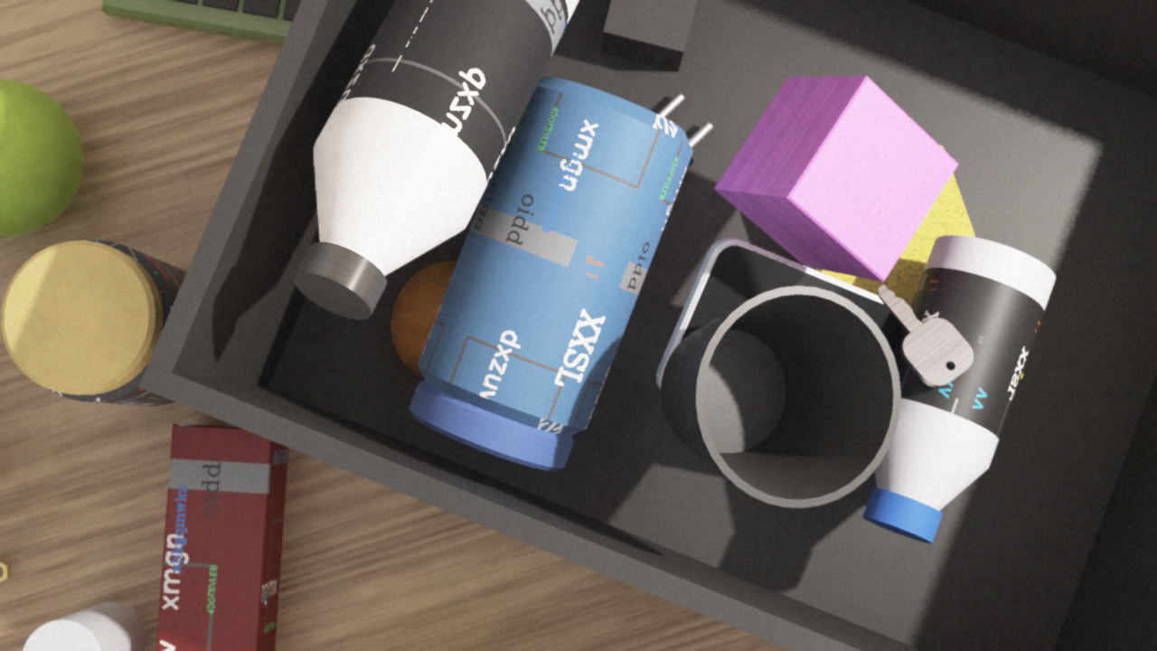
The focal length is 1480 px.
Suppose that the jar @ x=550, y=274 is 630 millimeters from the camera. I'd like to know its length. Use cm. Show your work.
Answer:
Depth ≈ 63.0 cm (your figure)
Edges: (481, 449), (617, 96)
Span in pixels = √((617 - 481)² + (449 - 96)²) = 378 px
Real span = depth × span in pixels / focal length = 63.0 × 378 / 1480 = 16.1 cm
